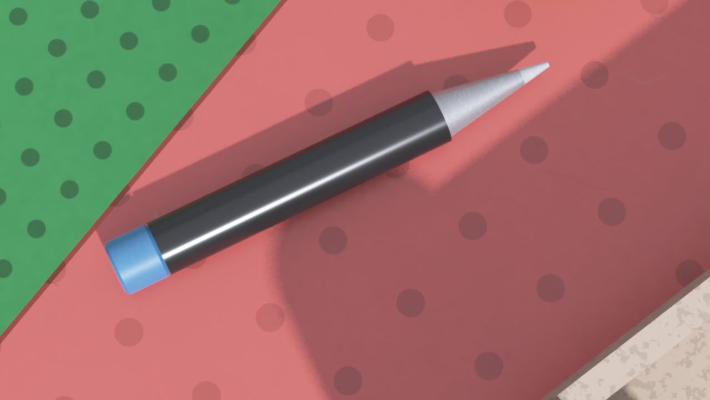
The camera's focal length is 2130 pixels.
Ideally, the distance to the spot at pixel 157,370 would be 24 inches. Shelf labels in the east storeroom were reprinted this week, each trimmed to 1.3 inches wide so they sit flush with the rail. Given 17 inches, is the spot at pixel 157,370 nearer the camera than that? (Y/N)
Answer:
N
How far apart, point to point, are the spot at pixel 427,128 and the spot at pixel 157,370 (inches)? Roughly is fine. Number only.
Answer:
4
